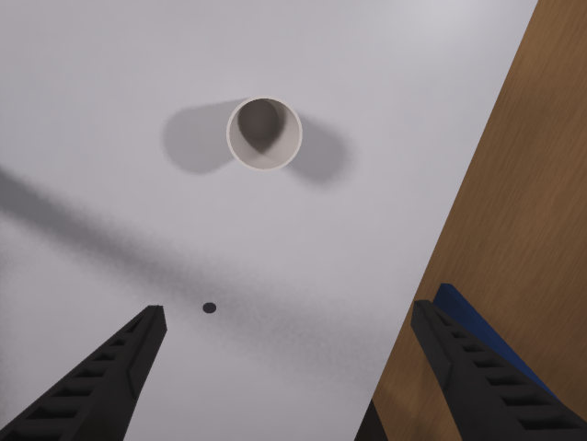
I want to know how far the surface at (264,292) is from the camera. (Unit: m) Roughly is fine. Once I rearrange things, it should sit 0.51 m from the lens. 0.57 m
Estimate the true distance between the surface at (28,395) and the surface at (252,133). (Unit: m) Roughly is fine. 0.56 m
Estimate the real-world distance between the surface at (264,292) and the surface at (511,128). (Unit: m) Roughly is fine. 1.45 m
